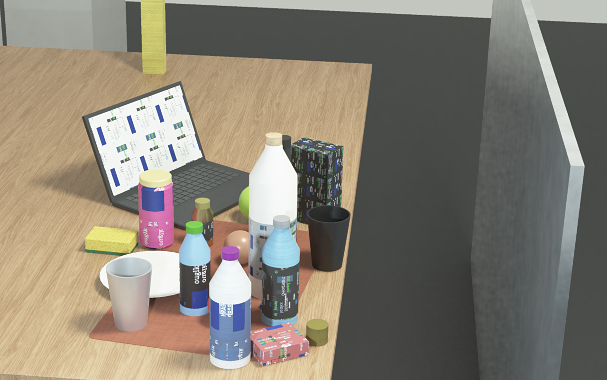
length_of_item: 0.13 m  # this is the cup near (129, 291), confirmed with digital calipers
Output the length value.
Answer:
0.13 m.
